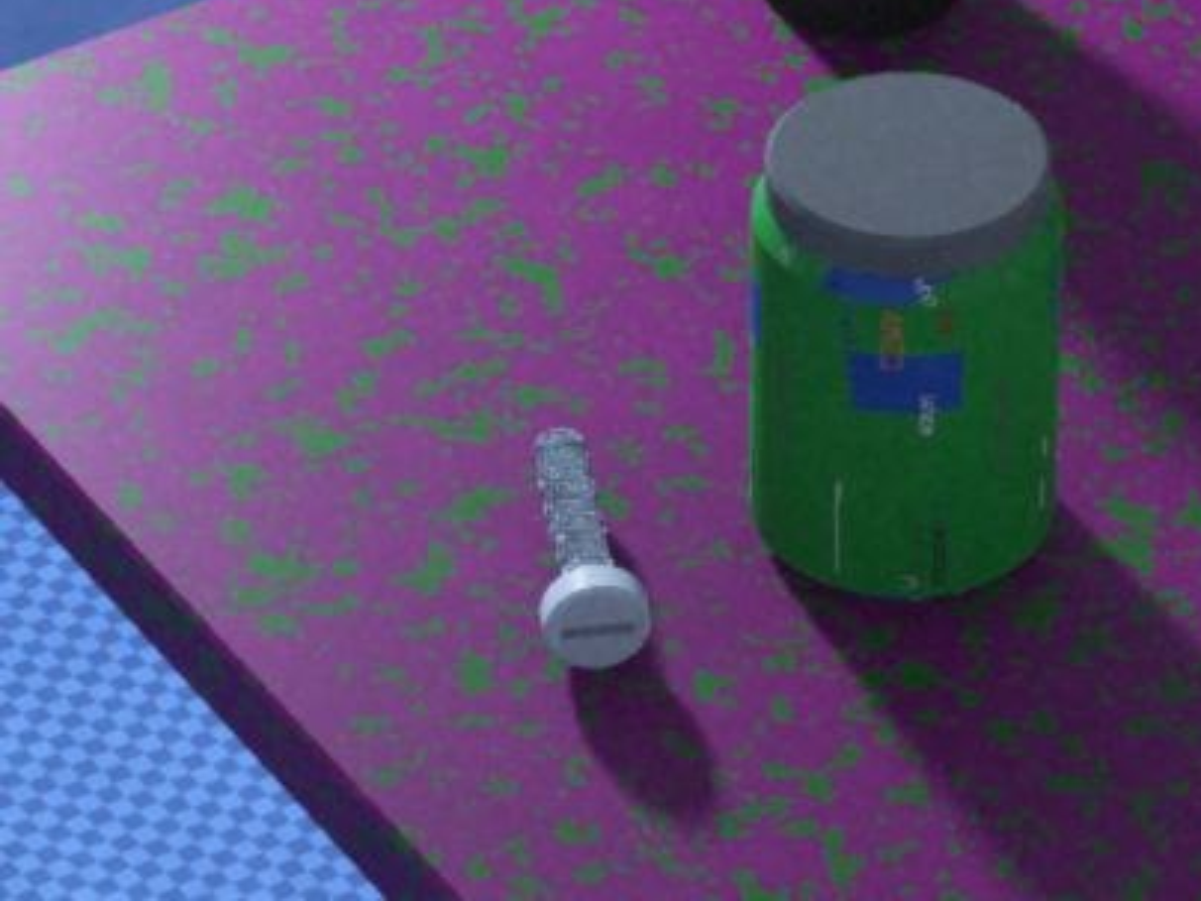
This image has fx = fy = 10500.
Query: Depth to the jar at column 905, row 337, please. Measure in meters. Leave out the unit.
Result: 2.94
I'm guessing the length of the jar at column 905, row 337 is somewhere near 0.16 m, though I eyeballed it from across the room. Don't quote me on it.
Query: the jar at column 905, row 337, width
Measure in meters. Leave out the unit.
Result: 0.09
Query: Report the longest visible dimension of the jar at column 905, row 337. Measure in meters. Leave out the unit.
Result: 0.15
